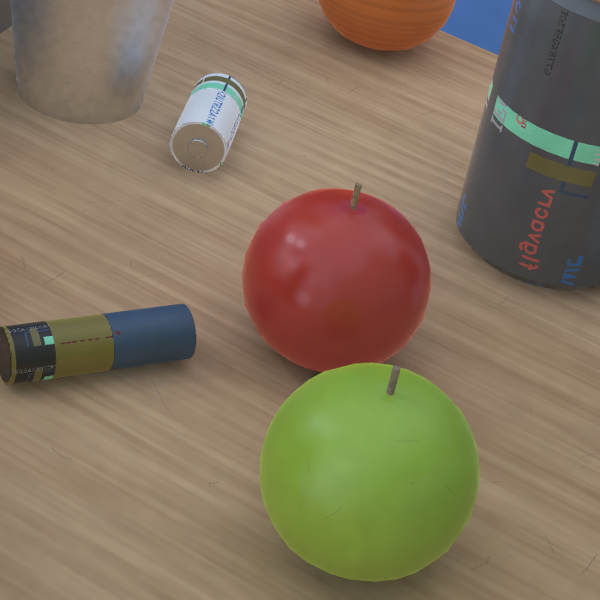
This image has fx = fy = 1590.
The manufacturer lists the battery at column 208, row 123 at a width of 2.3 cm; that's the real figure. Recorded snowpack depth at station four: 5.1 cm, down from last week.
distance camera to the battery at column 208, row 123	64.1 cm
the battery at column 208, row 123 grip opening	2.3 cm
